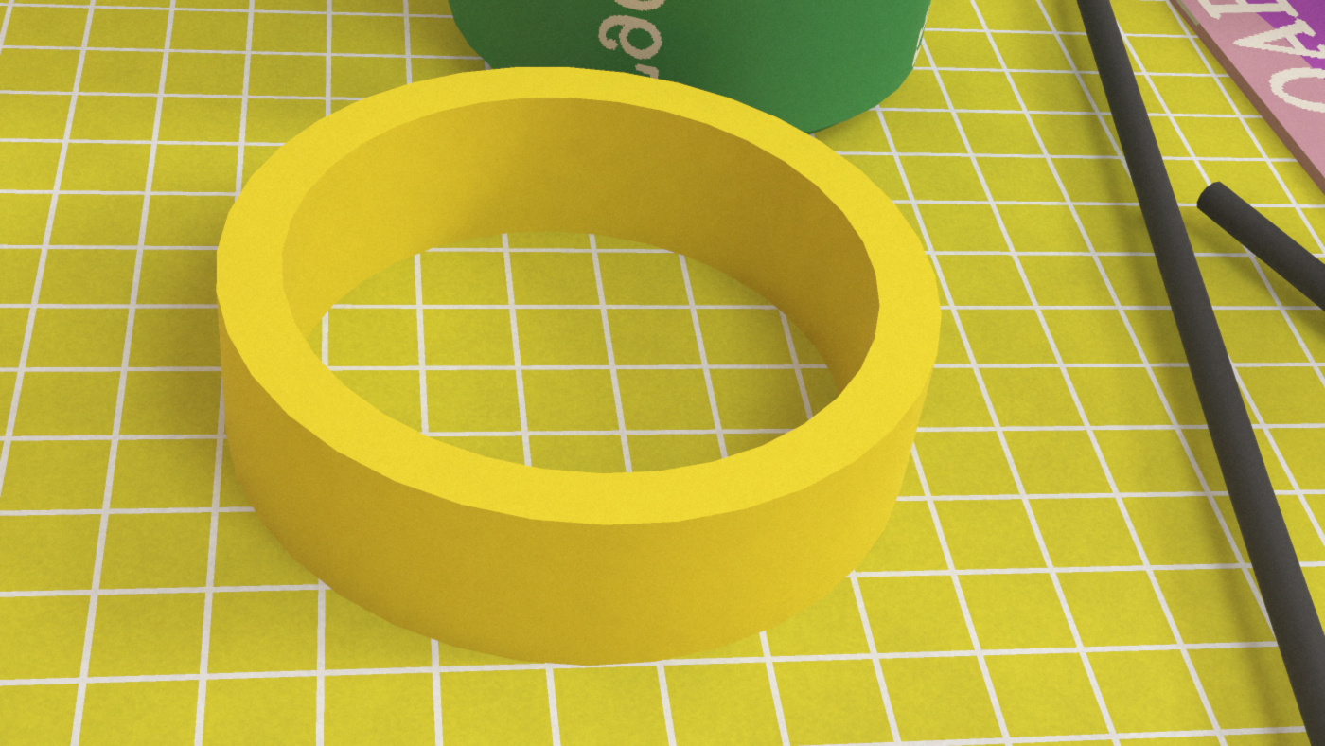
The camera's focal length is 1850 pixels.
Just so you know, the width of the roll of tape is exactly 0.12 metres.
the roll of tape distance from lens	0.281 metres
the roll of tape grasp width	0.12 metres
